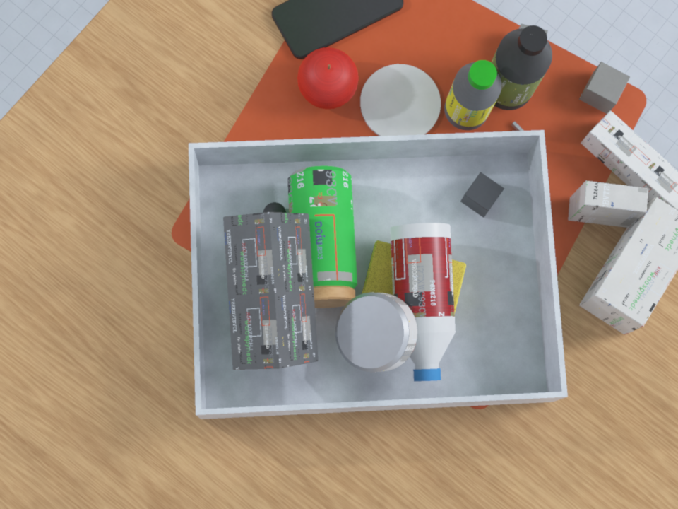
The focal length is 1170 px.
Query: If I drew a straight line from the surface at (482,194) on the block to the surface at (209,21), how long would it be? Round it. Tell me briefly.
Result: Roughly 0.4 m in a straight line.
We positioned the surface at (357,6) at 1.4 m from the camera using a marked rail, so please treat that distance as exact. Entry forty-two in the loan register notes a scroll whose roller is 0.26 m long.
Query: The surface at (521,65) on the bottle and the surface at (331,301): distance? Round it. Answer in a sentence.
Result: I get 0.3 m.
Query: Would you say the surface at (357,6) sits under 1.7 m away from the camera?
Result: Yes
